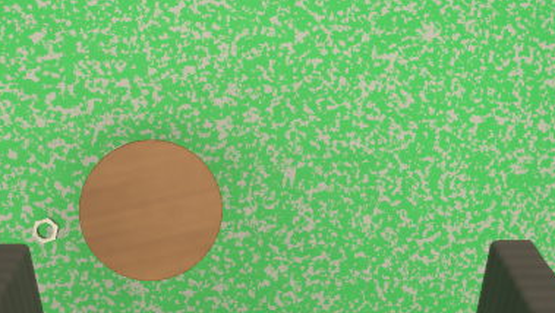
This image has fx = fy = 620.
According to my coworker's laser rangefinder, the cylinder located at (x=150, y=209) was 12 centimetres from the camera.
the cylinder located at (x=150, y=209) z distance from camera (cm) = 12
